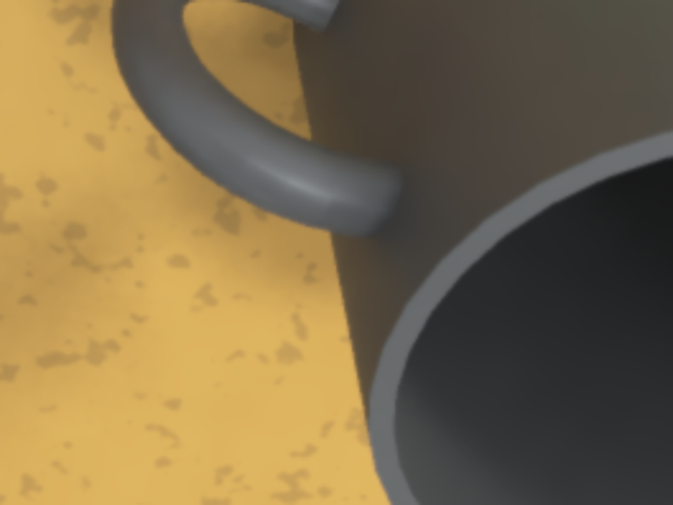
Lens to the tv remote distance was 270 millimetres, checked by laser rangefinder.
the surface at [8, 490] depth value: 281 millimetres
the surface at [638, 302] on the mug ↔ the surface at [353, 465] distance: 115 millimetres
